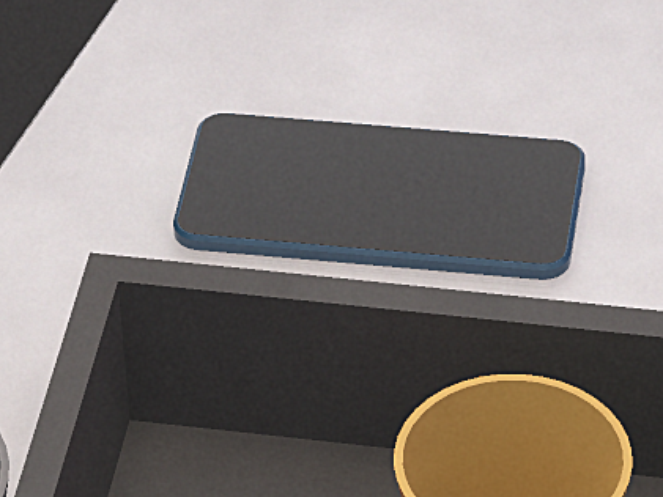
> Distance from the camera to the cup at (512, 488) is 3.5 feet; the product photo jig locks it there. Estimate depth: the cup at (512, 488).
3.5 feet
